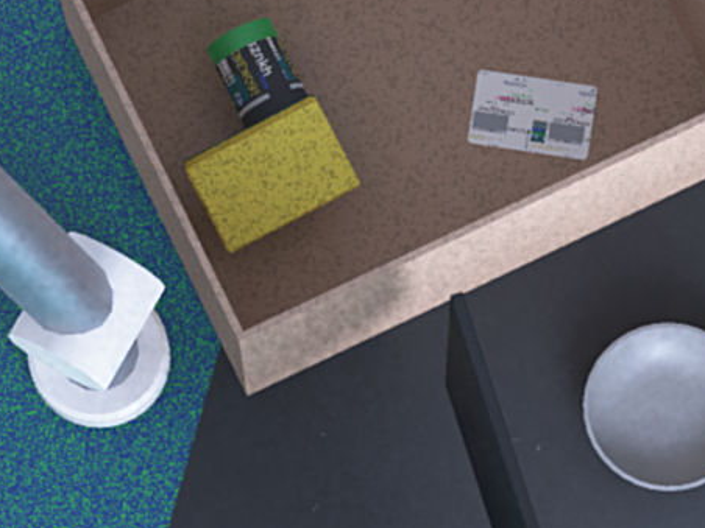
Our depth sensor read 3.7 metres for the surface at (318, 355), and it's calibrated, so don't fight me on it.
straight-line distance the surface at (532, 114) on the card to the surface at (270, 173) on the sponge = 0.19 metres
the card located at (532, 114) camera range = 3.75 metres
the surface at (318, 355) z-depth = 3.7 metres
